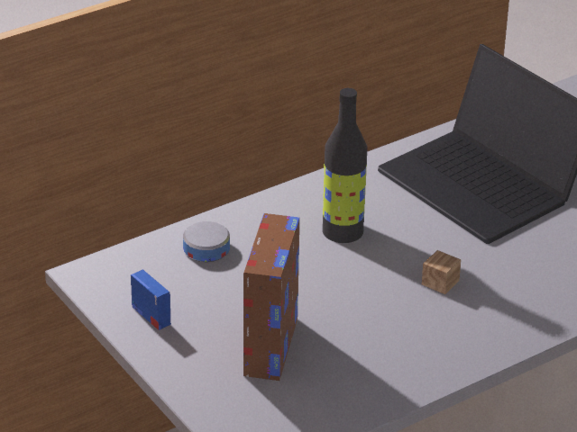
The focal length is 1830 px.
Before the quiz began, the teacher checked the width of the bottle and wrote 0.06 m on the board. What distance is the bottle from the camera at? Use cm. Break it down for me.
Real size = 6.0 cm (from the question)
Edge pixels: (325, 164), (366, 166)
Apparent size = sqrt((366 - 325)^2 + (166 - 164)^2) = 41 px
Distance from the camera = focal length * real size / apparent size = 1830 * 6.0 / 41 = 267.8 cm
